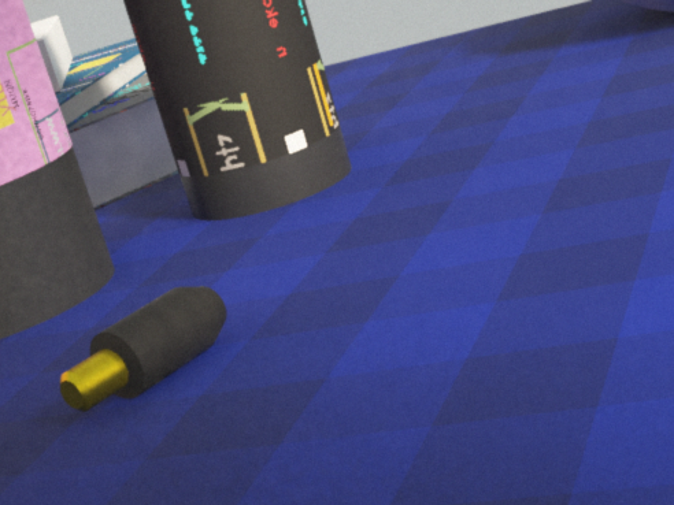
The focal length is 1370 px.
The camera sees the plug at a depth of 0.295 meters.
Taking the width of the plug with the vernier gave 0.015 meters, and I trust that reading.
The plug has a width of 0.015 meters.
